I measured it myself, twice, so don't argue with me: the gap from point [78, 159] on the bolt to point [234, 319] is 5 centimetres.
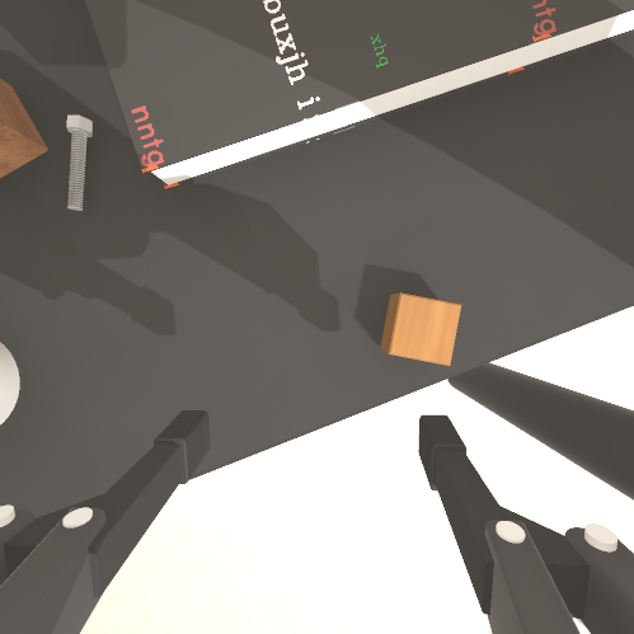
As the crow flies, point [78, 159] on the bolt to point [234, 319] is 5 centimetres.
